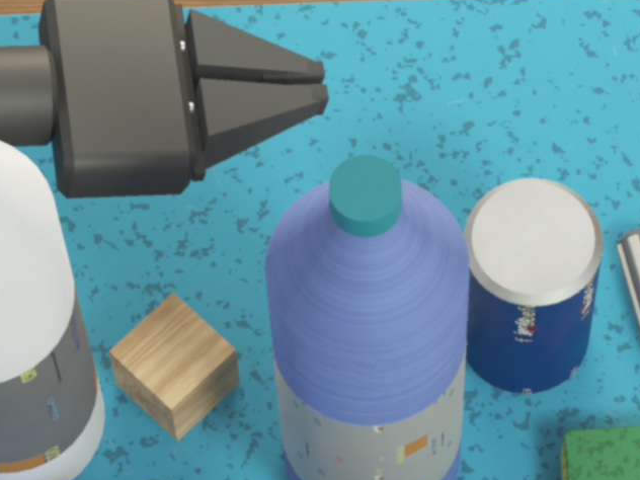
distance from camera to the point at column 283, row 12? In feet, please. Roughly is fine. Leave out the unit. 5
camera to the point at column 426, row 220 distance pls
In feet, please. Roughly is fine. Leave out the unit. 4
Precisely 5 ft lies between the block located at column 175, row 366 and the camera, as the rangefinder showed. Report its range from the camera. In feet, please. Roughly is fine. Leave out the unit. 5
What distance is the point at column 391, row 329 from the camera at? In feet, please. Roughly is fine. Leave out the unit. 4
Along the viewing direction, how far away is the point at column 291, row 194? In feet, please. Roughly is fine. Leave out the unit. 5
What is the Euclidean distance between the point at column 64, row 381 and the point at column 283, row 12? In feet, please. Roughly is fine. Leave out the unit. 1
